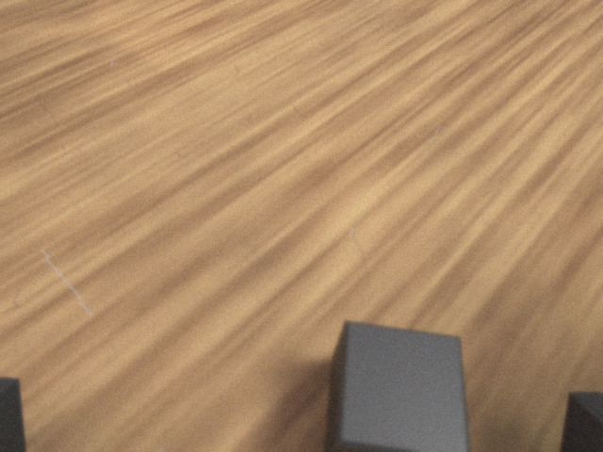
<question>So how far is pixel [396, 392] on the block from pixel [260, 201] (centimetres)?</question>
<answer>7</answer>
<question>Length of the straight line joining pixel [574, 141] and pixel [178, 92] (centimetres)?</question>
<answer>13.7</answer>
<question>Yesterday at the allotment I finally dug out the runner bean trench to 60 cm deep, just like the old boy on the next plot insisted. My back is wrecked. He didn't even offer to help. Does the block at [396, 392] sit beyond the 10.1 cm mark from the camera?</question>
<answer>No</answer>
